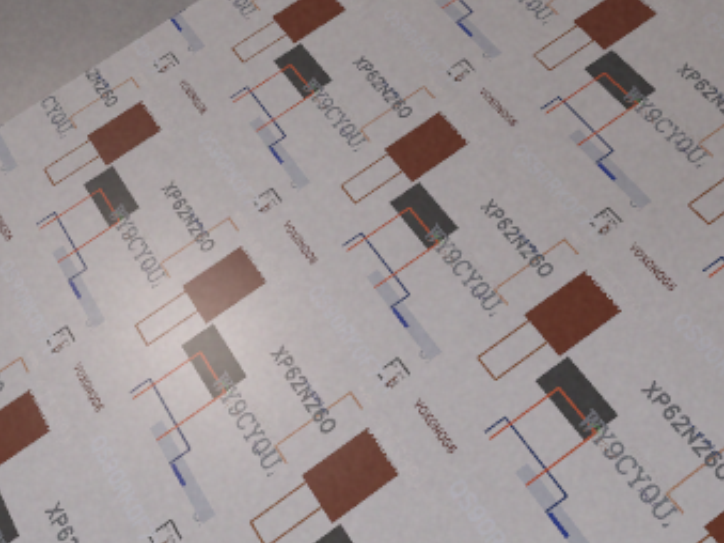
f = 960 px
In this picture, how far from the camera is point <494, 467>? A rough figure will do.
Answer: about 18 cm
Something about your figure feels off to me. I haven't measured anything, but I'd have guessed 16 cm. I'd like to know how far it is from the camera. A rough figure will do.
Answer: about 18 cm
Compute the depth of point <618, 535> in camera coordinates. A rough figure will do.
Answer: about 16 cm
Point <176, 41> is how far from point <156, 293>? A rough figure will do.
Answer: about 7 cm
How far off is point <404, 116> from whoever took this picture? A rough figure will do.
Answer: about 22 cm
